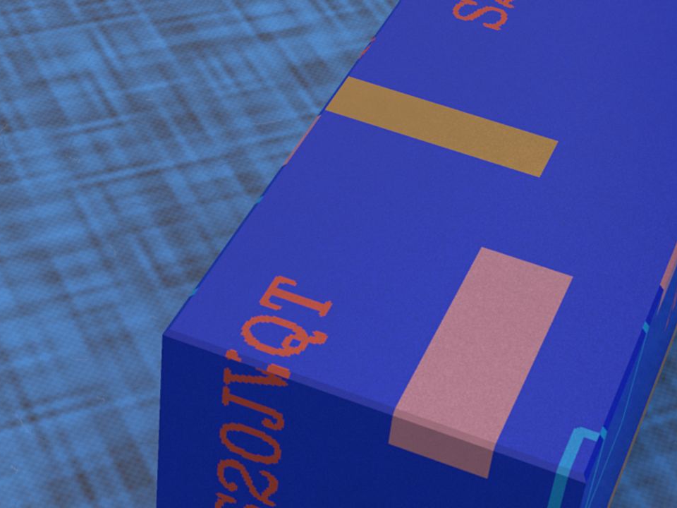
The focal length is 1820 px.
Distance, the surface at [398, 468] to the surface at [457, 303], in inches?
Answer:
1.1
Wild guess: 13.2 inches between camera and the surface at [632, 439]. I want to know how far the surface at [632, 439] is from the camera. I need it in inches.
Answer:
13.8
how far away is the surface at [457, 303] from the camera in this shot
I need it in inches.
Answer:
11.1
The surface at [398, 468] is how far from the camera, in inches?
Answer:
10.6
